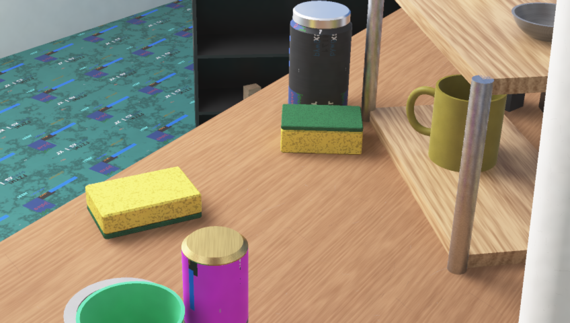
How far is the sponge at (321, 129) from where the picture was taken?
I'd estimate 111.5 centimeters.
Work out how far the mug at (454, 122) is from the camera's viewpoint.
Approximately 104 centimeters.
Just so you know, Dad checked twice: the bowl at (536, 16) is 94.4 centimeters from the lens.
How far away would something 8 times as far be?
It works out to 755.2 centimeters.
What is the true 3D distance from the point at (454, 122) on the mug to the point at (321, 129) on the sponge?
It comes to 16.9 centimeters.
